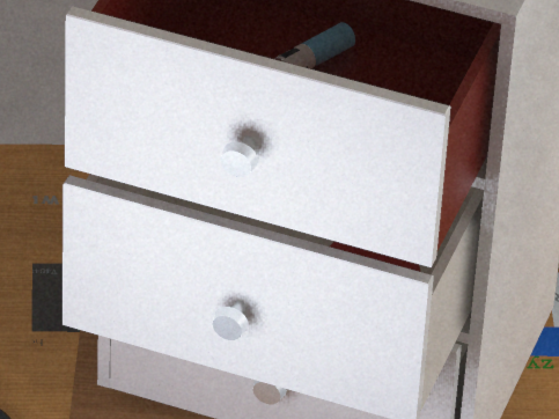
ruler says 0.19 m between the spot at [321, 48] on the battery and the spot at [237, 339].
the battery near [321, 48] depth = 2.36 m
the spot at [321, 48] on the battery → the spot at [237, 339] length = 0.19 m
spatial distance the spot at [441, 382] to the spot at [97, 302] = 0.23 m
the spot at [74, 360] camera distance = 2.55 m
